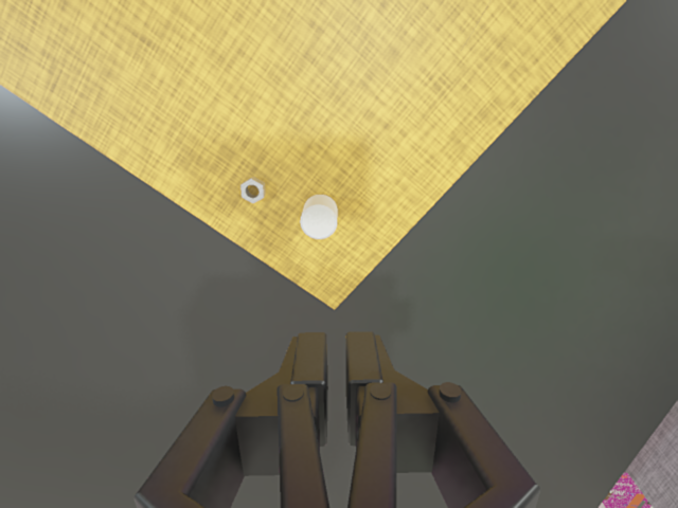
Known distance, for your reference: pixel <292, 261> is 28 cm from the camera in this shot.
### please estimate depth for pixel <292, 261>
28 cm

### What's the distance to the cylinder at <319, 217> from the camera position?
23.7 cm

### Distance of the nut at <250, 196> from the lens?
25.4 cm

